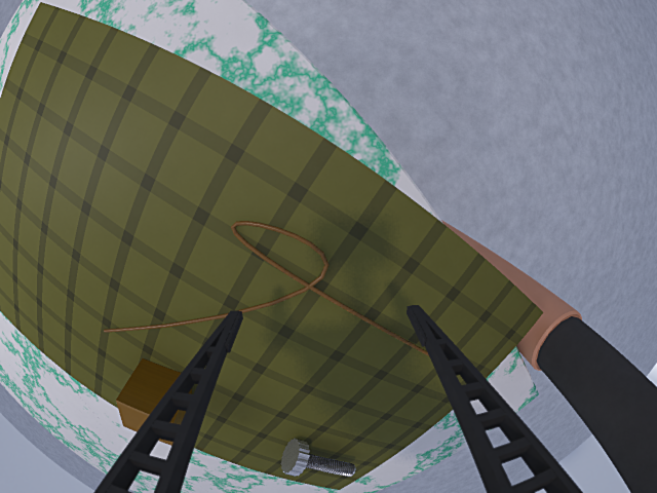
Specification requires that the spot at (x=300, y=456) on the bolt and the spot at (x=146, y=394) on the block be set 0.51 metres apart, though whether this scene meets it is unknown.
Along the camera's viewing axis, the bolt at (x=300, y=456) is 0.26 metres out.
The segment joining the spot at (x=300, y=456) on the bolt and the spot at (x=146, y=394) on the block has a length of 0.18 metres.
